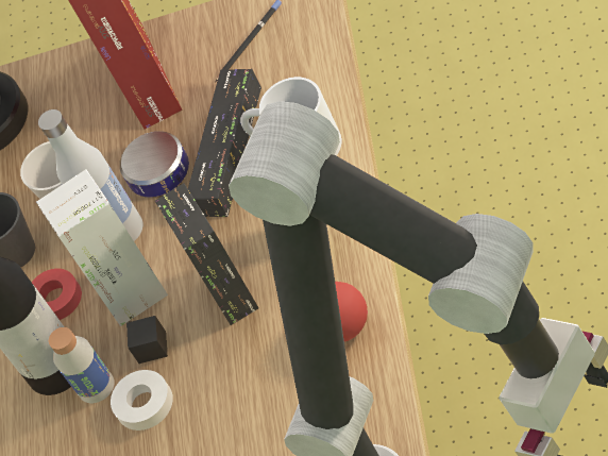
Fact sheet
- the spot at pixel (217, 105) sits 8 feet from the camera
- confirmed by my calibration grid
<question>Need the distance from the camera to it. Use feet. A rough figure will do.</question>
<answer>8 feet</answer>
